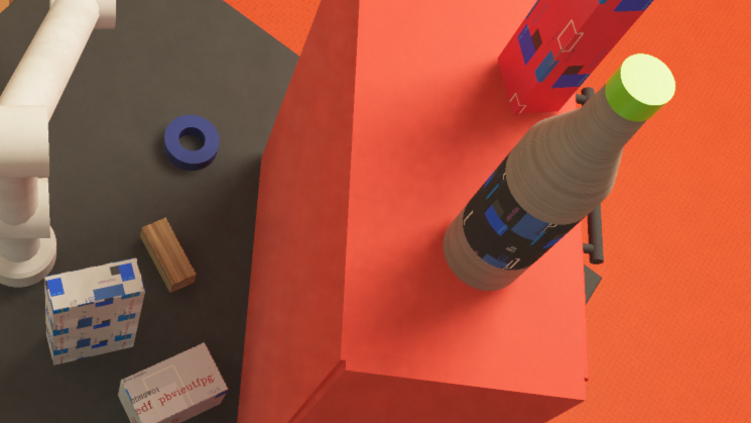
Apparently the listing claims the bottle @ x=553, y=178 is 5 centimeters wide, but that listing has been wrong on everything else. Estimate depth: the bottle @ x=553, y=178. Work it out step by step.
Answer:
Real size ≈ 5.8 cm
Edge pixels: (525, 134), (596, 206)
Size in pixels = √((596 − 525)² + (206 − 134)²) = 101 px
Focal length ≈ 1050 px
Depth = focal length × real size / size in pixels = 1050 × 5.8 / 101 = 60.3 cm
